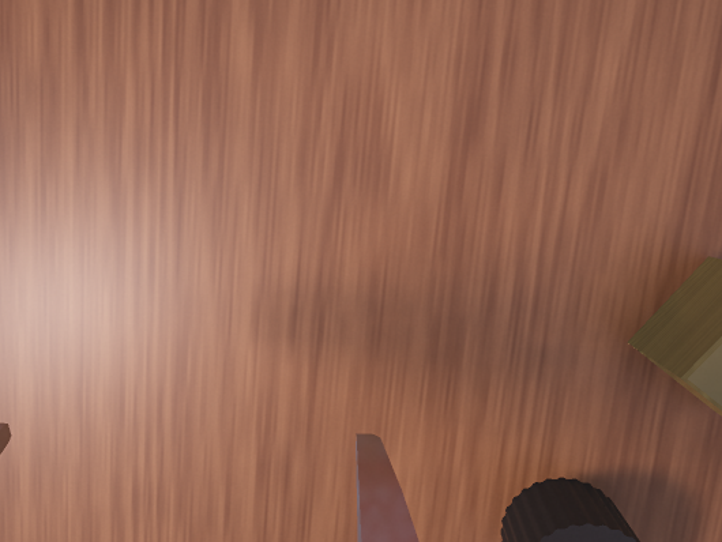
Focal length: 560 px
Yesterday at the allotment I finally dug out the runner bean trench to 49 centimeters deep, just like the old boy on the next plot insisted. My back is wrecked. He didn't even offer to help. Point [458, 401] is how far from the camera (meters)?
0.19 m
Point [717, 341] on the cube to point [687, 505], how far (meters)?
0.076 m
